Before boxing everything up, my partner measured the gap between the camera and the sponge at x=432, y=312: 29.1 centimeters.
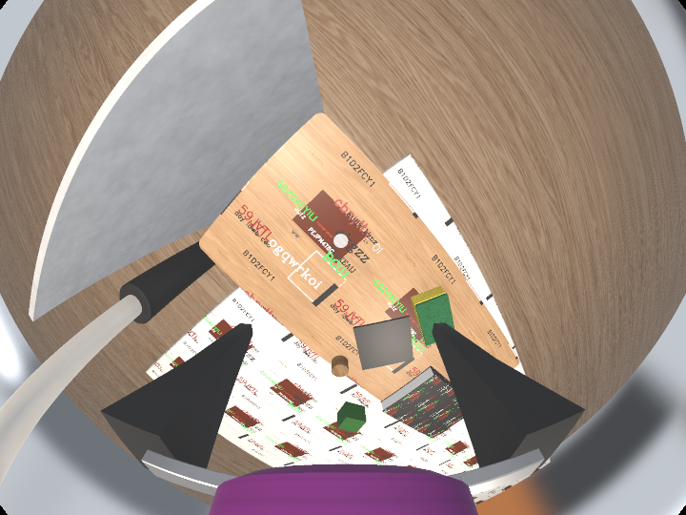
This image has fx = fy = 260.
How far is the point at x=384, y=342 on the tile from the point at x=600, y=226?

155.3 centimeters

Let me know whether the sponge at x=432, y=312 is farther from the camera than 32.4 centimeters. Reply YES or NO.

NO

